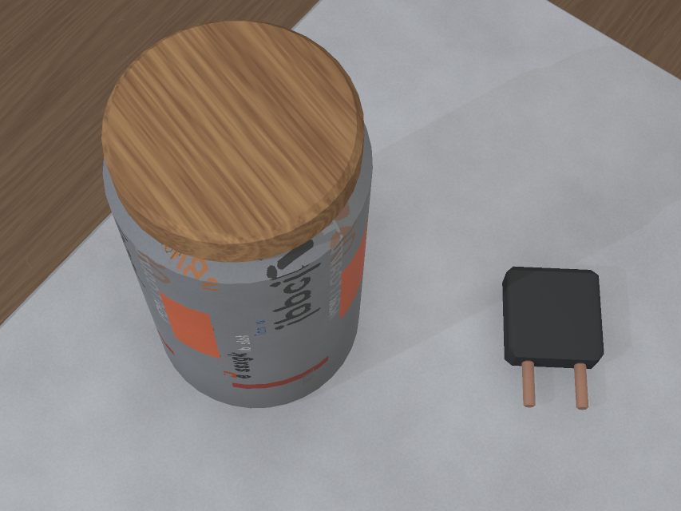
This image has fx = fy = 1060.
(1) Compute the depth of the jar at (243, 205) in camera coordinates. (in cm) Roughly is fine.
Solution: 27 centimetres
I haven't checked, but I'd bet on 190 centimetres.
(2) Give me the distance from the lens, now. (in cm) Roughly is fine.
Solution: 27 centimetres
